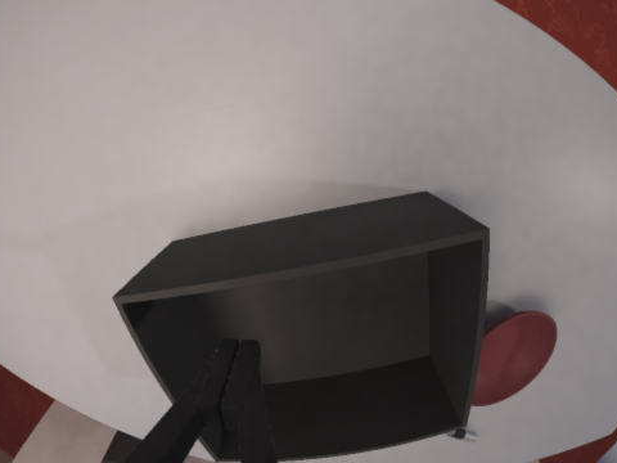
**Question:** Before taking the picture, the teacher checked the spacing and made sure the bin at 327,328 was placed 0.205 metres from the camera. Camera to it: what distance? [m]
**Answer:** 0.205 metres

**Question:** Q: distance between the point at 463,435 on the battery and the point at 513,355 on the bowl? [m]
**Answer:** 0.106 metres

